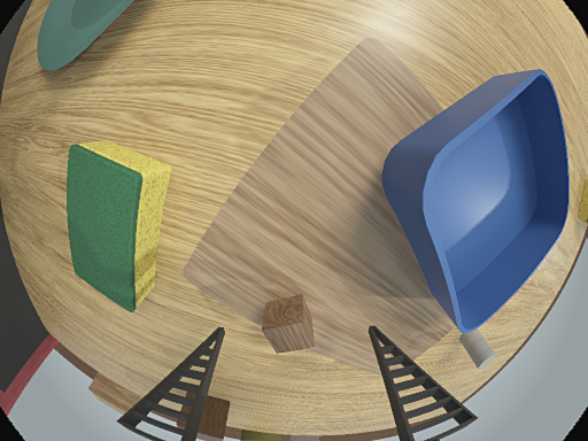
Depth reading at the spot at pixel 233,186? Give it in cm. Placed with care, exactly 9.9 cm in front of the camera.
9.9 cm
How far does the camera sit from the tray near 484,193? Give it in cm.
9.7 cm
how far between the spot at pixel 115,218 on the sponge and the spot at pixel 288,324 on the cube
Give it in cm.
9.7 cm
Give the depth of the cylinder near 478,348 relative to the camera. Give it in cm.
12.1 cm
